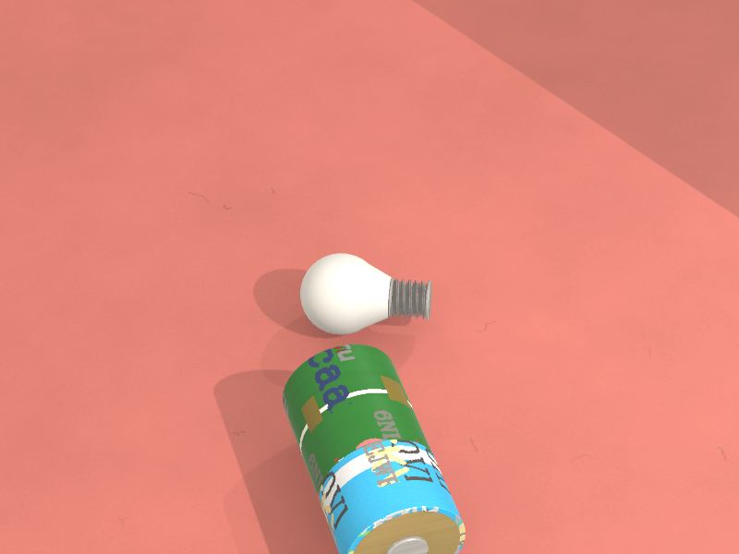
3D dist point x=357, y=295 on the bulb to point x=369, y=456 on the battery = 2.9 in
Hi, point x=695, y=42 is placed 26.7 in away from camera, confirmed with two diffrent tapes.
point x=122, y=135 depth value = 25.5 in
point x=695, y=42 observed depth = 26.7 in
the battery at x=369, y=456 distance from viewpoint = 20.1 in
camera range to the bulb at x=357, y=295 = 22.4 in
